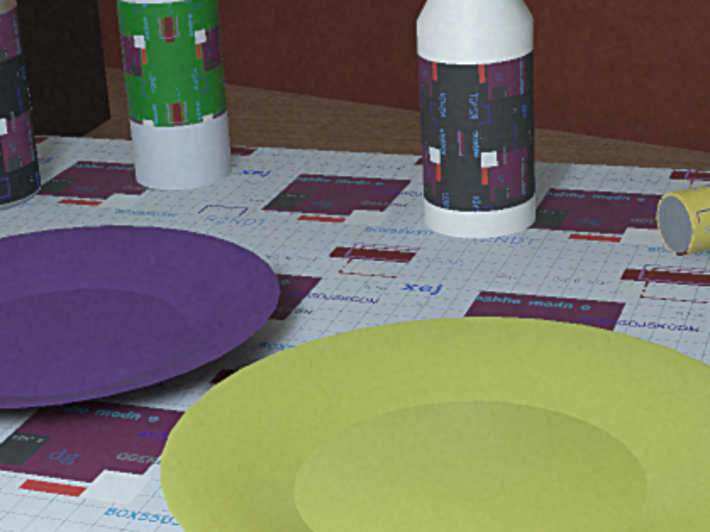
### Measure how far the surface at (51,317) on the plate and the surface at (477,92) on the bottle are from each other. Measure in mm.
247 mm.

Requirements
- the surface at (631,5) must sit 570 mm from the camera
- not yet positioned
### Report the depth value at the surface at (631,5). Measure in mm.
3615 mm.

